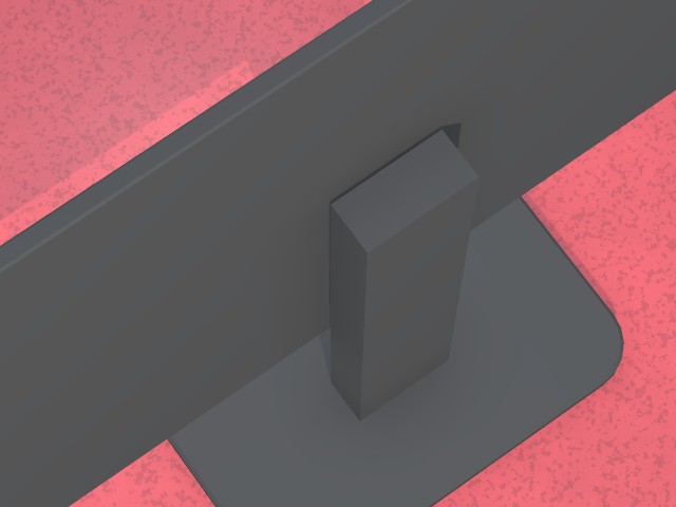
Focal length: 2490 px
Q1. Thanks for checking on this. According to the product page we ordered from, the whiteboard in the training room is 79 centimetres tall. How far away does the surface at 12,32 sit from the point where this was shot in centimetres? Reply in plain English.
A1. 131.5 centimeters or so.

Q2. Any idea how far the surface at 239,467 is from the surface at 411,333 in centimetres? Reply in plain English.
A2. Roughly 13.7 centimeters in a straight line.

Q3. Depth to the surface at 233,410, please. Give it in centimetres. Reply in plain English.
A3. It's about 124.1 centimeters away.

